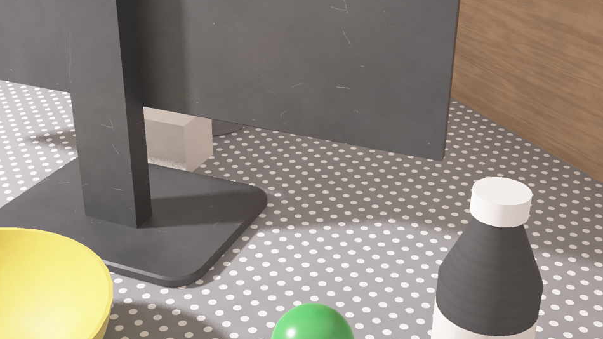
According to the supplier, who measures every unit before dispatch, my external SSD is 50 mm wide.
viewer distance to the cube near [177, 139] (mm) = 791
